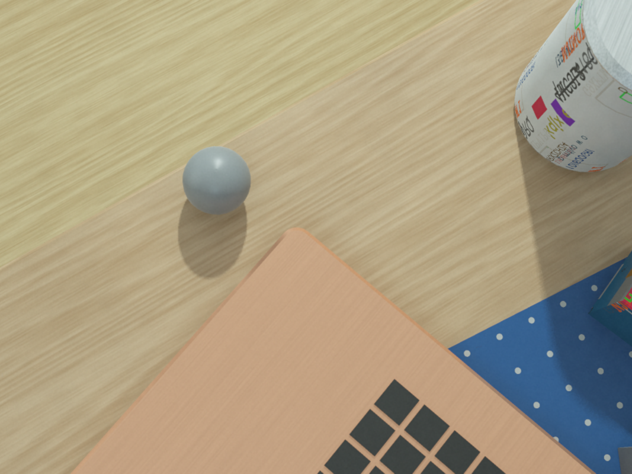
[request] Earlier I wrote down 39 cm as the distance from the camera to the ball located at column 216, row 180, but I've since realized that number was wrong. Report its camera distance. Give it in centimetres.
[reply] Approximately 44.7 cm.
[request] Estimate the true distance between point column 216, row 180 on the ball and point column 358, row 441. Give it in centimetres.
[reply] Approximately 14.4 cm.
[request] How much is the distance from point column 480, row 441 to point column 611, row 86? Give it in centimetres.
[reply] Approximately 17.8 cm.
